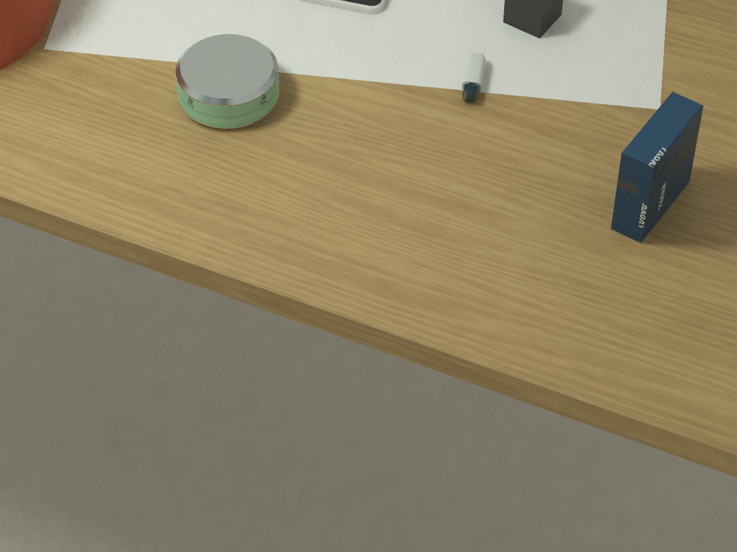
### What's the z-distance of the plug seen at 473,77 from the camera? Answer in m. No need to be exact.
around 1.6 metres

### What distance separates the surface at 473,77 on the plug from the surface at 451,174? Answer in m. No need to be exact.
around 0.1 metres

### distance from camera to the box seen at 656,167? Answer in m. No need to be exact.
around 1.5 metres

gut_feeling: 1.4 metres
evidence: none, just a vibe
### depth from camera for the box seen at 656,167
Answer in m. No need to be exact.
around 1.5 metres

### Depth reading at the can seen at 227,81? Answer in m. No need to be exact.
around 1.6 metres

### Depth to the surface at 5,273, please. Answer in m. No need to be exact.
around 2.4 metres

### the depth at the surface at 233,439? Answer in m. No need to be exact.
around 2.3 metres

